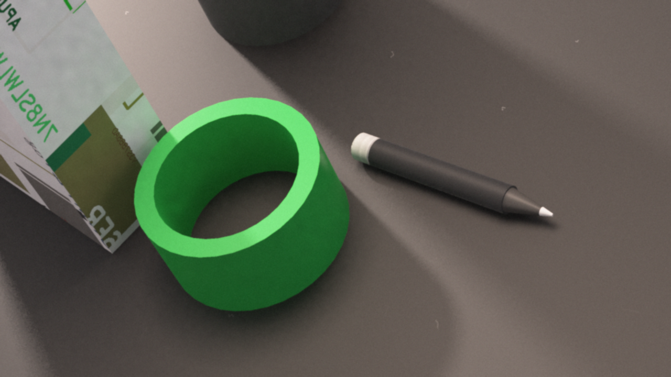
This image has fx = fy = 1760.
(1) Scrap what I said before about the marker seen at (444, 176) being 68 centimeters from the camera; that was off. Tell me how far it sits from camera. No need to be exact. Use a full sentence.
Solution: The range from the camera to the marker seen at (444, 176) is 86 centimeters.
